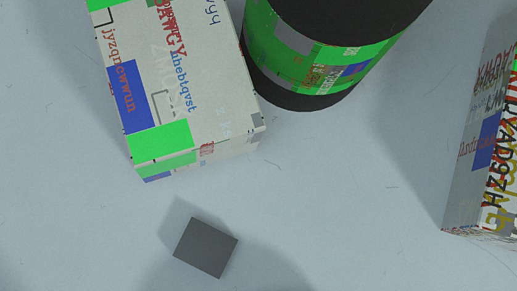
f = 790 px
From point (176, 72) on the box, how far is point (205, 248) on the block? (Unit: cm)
8.7 cm
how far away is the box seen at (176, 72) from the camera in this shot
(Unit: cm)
30.2 cm
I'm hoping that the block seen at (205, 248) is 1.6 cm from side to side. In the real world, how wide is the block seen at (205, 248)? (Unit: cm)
2.3 cm
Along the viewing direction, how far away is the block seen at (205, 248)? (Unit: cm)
34.6 cm
